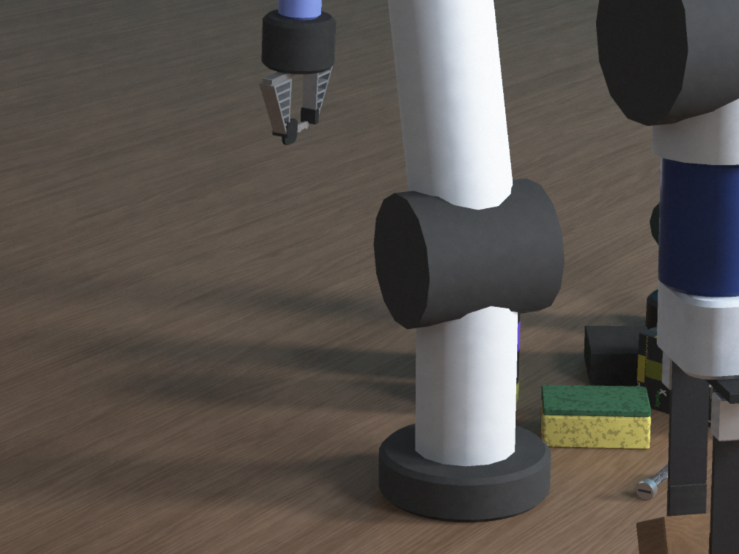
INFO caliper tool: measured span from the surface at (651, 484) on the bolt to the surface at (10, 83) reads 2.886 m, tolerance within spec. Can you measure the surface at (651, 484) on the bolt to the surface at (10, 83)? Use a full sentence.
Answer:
Going straight from the surface at (651, 484) on the bolt to the surface at (10, 83) covers 2.886 m.
